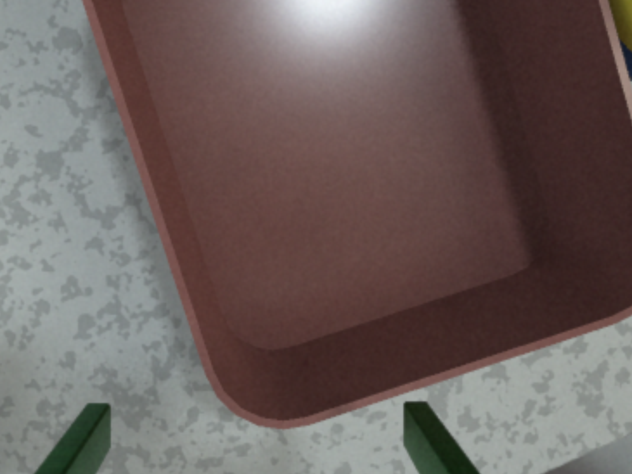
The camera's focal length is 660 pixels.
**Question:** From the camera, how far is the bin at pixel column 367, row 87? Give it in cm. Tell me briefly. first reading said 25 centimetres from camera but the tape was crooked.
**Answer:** Close to 26.2 centimetres.

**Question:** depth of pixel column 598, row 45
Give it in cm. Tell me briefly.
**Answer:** Around 20.1 centimetres.

